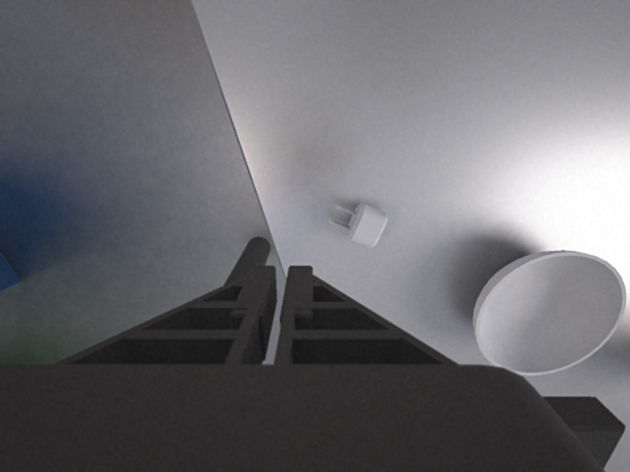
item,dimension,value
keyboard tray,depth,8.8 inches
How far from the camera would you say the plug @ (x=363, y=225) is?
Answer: 8.4 inches
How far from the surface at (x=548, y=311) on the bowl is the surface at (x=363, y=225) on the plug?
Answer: 7.7 inches
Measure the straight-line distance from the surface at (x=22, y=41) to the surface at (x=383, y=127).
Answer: 49.4 inches
